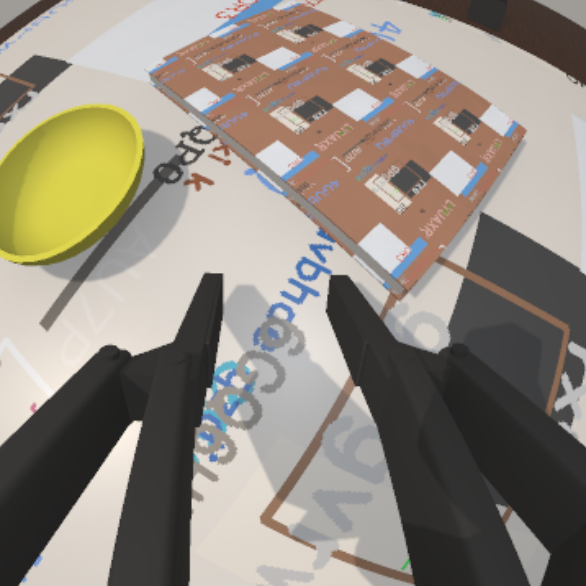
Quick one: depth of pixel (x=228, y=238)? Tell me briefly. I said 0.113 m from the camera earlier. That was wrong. The depth at pixel (x=228, y=238) is 0.144 m.
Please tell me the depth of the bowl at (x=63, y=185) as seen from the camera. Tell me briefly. The bowl at (x=63, y=185) is at a depth of 0.148 m.
